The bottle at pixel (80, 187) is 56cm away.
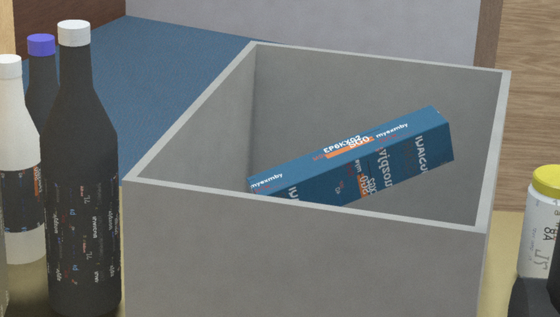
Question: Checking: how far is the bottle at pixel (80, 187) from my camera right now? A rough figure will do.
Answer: 56cm.

